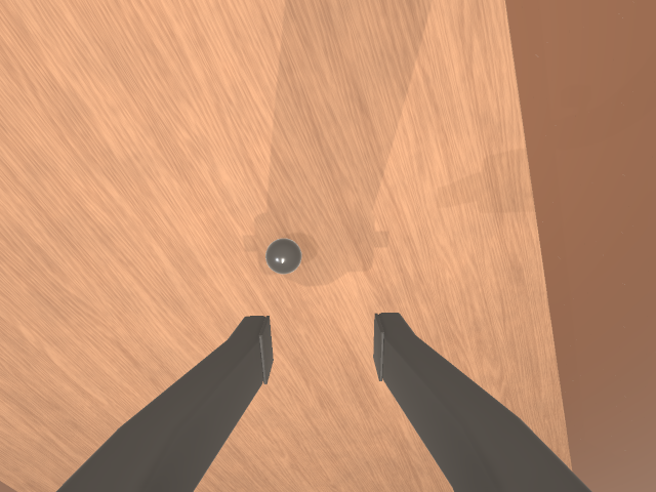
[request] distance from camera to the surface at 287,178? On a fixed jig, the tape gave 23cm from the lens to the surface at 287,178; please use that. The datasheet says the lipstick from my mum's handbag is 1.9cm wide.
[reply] 23cm
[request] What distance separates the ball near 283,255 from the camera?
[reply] 22.4cm
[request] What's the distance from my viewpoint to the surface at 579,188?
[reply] 91.7cm
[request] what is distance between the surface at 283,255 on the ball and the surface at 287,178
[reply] 6.5cm
